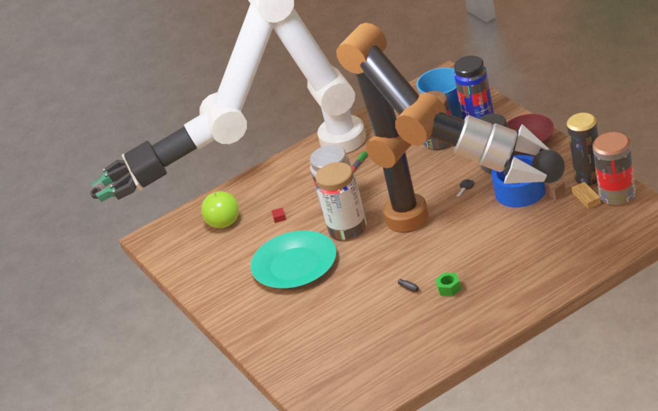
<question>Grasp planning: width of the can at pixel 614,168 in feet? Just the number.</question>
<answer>0.2</answer>
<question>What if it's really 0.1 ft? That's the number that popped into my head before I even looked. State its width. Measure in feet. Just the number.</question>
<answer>0.2</answer>
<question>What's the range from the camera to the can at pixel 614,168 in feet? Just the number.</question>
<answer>9.9</answer>
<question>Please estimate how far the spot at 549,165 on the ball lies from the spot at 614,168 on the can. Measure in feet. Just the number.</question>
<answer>0.7</answer>
